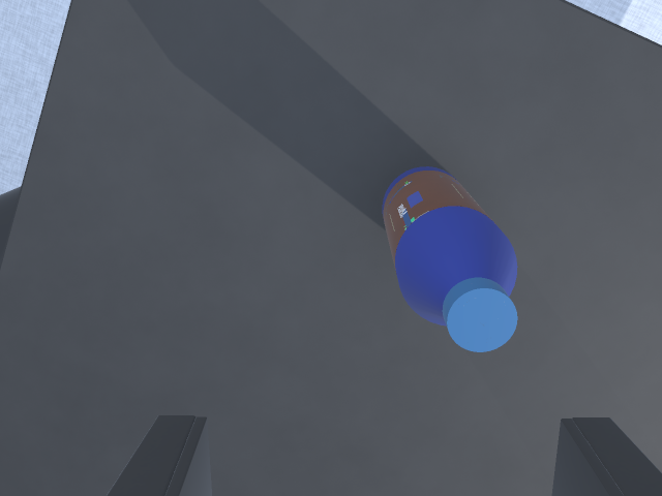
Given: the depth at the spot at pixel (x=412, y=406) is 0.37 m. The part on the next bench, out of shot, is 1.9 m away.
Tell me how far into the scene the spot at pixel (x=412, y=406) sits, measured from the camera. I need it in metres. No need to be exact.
0.37

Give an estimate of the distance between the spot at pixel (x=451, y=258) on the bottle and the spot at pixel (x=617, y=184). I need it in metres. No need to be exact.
0.16

